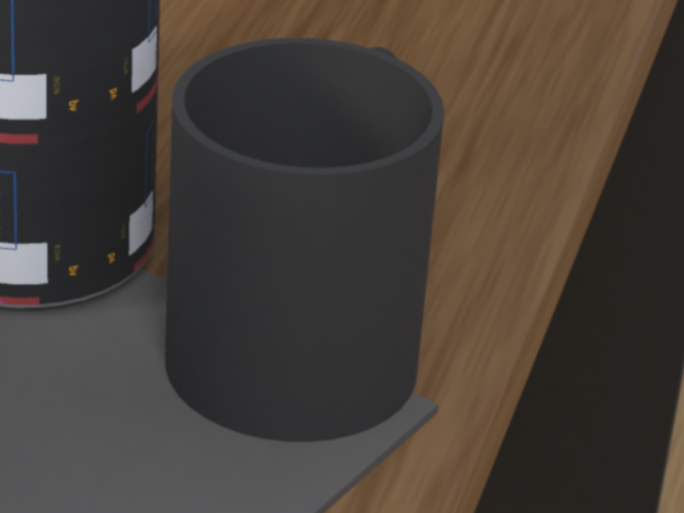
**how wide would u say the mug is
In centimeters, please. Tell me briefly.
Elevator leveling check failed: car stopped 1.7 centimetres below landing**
The width of the mug is 6.7 centimetres.

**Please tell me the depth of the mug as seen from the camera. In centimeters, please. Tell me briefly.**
The depth of the mug is 57.7 centimetres.

